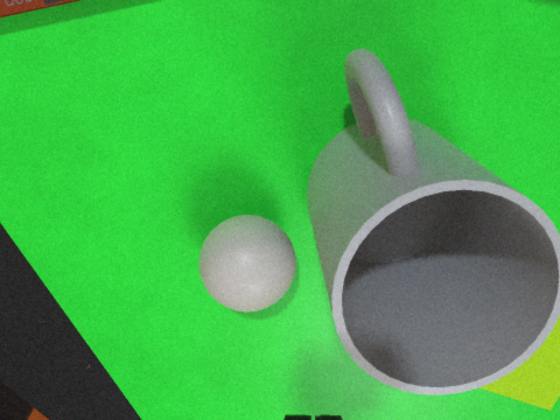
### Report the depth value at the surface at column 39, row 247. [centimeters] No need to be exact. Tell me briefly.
Roughly 27 centimetres.

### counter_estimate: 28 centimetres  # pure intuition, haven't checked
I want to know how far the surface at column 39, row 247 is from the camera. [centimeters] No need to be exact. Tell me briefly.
Maybe 27 centimetres.

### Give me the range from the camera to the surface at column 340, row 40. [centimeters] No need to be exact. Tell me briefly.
24 centimetres, roughly.

